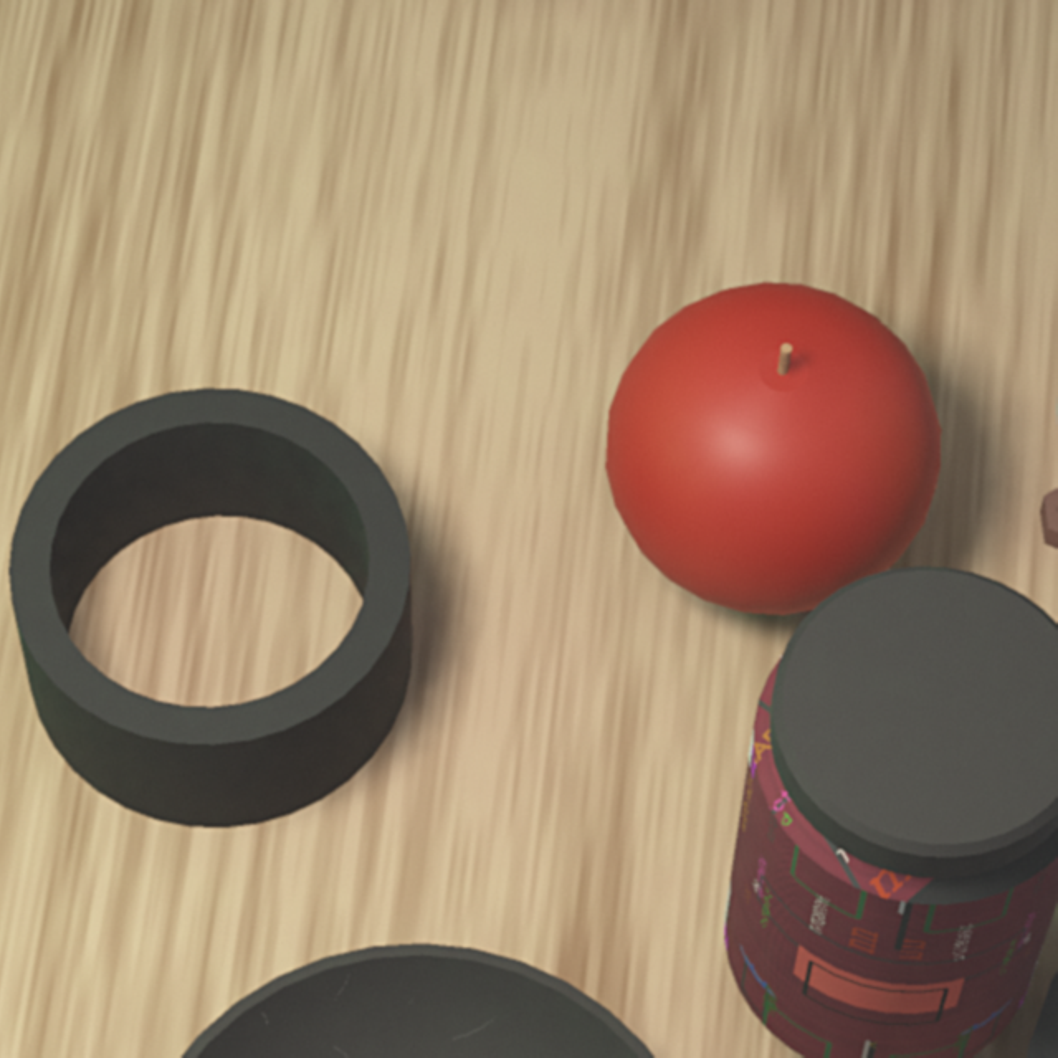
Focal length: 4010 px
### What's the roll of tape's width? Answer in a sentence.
I'd estimate 94 mm.

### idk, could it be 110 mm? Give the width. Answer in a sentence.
That'd be about 94 mm.

